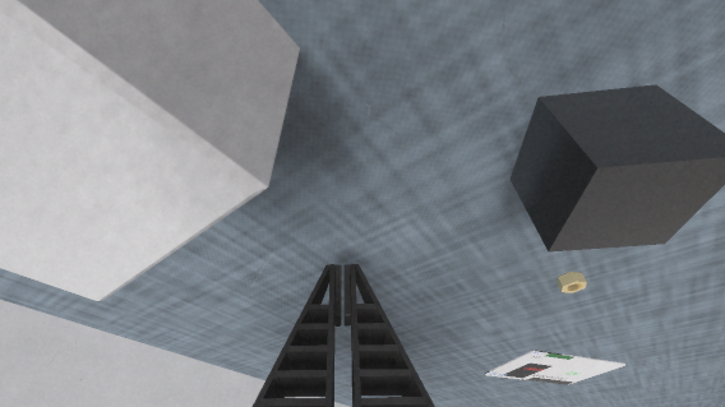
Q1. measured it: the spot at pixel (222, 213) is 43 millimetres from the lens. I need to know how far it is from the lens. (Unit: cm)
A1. 4.3cm.

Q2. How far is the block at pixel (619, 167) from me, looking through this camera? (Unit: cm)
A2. 6.7cm.

